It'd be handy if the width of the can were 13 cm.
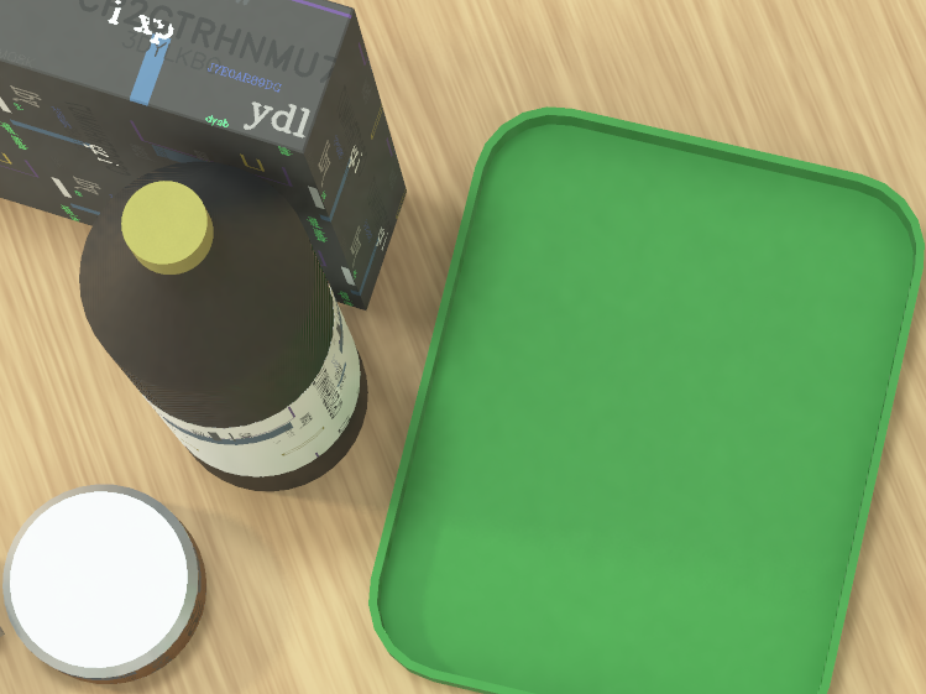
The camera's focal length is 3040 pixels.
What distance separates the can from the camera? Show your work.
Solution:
Physical size ~ 8.8 cm
Endpoints: (33, 513), (175, 656)
Size in pixels = sqrt((175 - 33)**2 + (656 - 513)**2) = 202 px
Depth = focal length * physical size / size in pixels = 3040 * 8.8 / 202 = 132.4 cm
